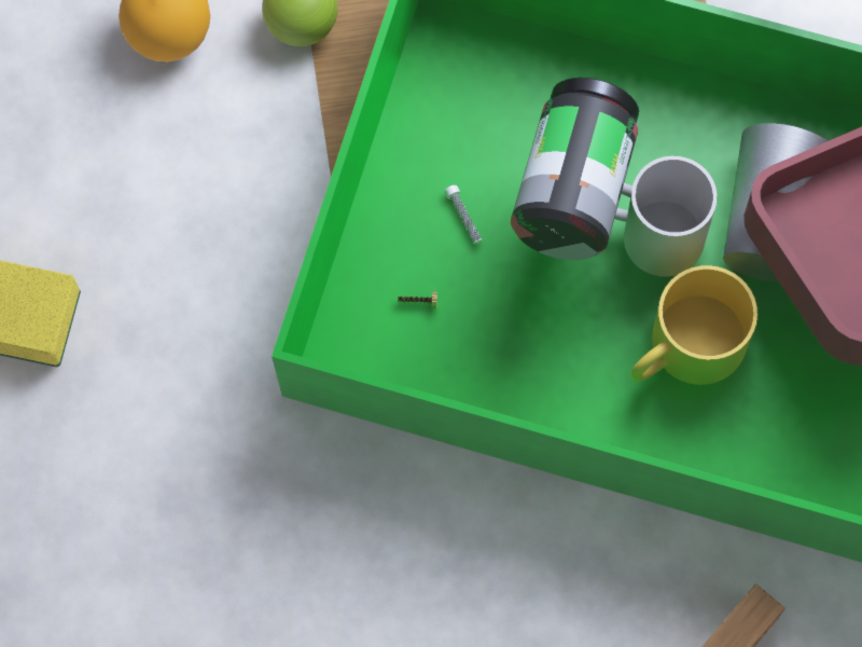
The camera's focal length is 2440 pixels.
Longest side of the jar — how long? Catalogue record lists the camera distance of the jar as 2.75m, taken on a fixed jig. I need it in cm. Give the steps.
Distance = 275.0 cm (your figure)
Opposite edges: (552, 255), (600, 80)
Apparent size = √((600 − 552)² + (255 − 80)²) = 181 px
Physical size = distance × apparent size ÷ focal length = 275.0 × 181 ÷ 2440 = 20.4 cm
